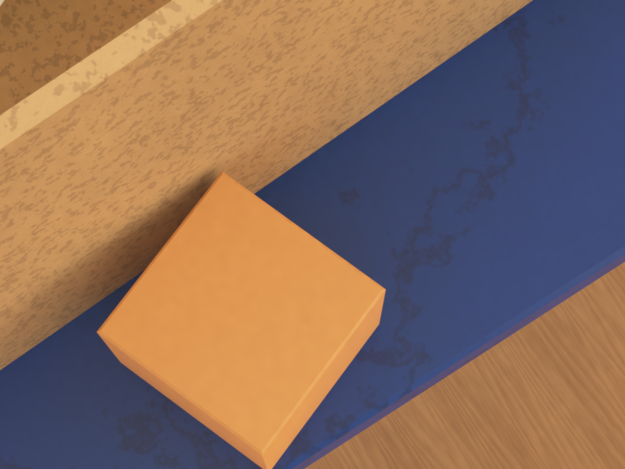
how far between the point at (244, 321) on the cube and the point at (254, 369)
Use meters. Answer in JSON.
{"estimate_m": 0.014}

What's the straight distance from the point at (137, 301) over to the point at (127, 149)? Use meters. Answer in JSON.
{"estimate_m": 0.066}

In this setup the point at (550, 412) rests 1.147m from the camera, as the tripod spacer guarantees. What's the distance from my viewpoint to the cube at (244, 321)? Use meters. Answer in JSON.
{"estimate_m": 0.46}

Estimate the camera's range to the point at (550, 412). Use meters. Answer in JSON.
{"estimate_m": 1.147}

